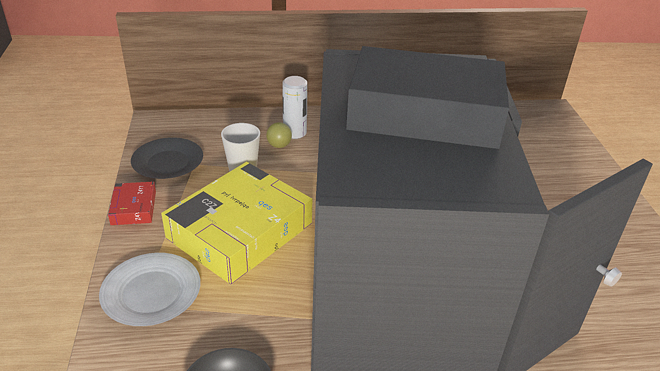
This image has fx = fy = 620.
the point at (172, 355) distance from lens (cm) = 92.9
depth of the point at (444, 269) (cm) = 74.9
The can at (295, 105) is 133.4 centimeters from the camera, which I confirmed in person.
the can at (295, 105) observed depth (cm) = 133.4
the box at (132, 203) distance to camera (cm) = 115.8
